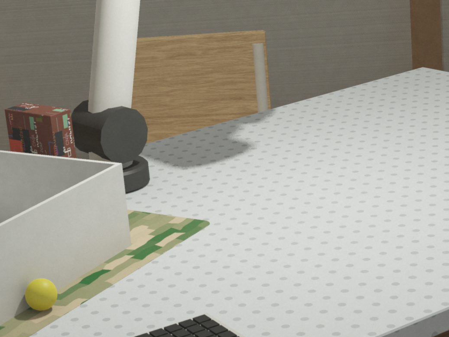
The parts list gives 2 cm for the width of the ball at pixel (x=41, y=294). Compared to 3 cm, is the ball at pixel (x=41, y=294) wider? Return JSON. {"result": false}
